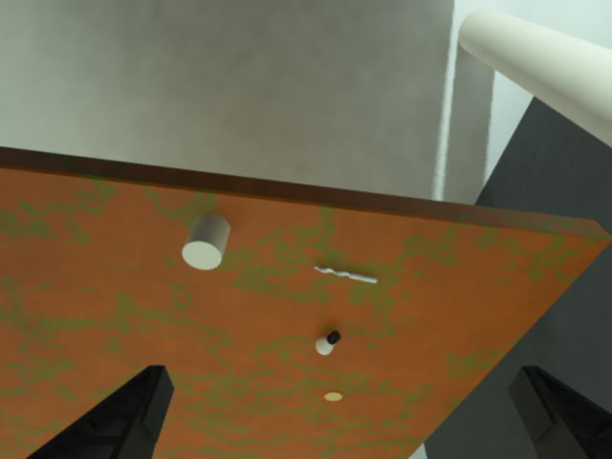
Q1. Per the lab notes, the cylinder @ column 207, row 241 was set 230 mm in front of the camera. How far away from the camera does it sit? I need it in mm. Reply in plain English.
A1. The depth of the cylinder @ column 207, row 241 is 230 mm.

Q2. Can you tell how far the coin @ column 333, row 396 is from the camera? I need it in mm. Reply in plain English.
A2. The camera sees the coin @ column 333, row 396 at a depth of 429 mm.

